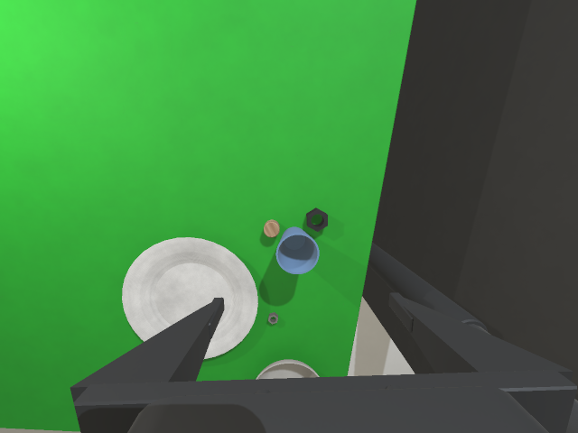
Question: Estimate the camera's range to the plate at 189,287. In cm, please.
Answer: Approximately 47.3 cm.

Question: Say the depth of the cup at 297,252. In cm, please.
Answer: 45.5 cm.

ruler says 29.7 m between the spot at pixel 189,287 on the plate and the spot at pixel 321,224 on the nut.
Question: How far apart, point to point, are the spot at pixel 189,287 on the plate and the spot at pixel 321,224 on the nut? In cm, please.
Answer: It looks closer to 29.7 cm, so I'd double-check that 29.7 m.

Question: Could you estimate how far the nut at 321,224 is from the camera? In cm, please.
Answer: Roughly 45.3 cm.

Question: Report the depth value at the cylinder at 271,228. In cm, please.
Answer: 43.7 cm or so.

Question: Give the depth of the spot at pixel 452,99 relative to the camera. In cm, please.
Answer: It's 78.5 cm away.

